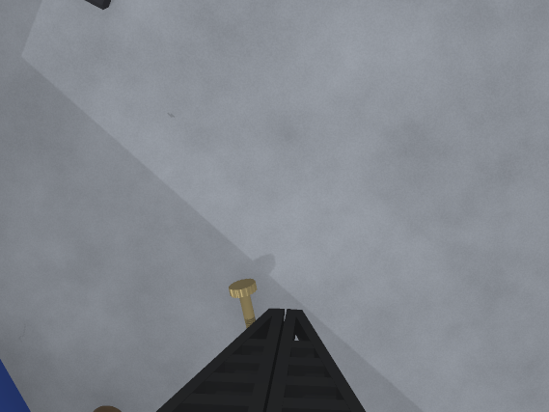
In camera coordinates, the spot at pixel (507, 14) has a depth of 19.6cm.
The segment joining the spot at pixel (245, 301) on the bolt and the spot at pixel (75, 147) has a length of 11.9cm.
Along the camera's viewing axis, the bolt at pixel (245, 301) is 23.8cm out.
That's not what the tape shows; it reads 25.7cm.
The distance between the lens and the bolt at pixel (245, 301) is 25.7cm.
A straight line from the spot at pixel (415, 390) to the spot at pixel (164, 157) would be 20.4cm long.
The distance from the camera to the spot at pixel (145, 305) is 27.9cm.
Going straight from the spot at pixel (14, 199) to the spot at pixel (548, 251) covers 30.6cm.
